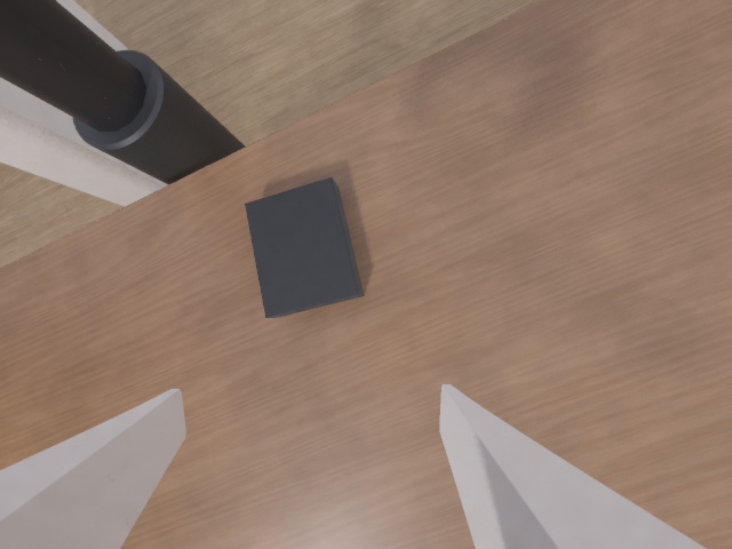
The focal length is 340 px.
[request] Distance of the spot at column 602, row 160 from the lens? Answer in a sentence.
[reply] I'd say 9 inches.
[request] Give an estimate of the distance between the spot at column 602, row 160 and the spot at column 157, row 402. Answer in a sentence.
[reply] I'd say 10.9 inches.
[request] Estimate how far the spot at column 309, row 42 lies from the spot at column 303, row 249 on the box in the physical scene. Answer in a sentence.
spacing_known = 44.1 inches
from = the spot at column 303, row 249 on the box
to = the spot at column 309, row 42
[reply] I get 44.1 inches.
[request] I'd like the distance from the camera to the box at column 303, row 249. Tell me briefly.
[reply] 9.3 inches from the camera.
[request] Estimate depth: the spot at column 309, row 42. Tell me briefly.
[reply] 42.6 inches from the camera.
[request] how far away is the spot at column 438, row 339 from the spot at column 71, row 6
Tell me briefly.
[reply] Straight line: 54.7 inches.
